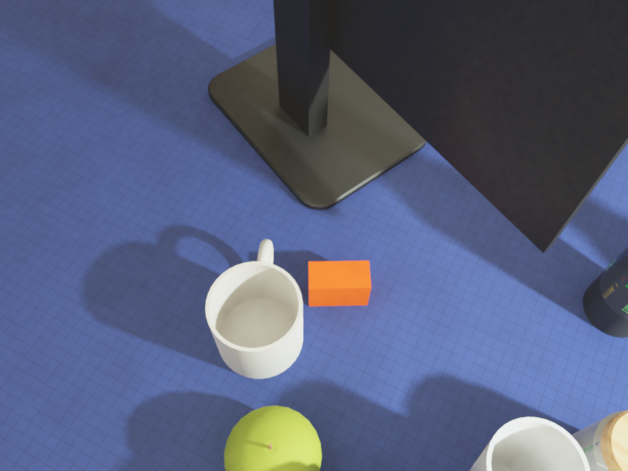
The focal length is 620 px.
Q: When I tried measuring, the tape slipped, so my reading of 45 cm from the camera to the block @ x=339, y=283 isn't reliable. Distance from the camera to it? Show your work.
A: True size ≈ 5.6 cm
Edges: (308, 284), (370, 282)
Size in the image = √((370 − 308)² + (284 − 282)²) = 62 px
Distance = focal length × true size ÷ size in the image = 620 × 5.6 ÷ 62 = 56.0 cm
